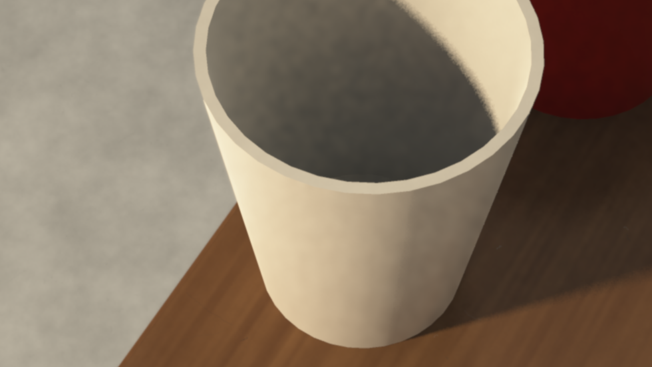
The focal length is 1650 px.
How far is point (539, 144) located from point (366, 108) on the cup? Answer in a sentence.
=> Going straight from point (366, 108) on the cup to point (539, 144) covers 6 cm.
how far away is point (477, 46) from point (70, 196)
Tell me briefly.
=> Point (70, 196) and point (477, 46) are 109 cm apart.
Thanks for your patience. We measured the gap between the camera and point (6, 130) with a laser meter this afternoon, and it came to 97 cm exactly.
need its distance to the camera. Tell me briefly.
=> The scene depth at point (6, 130) is 97 cm.
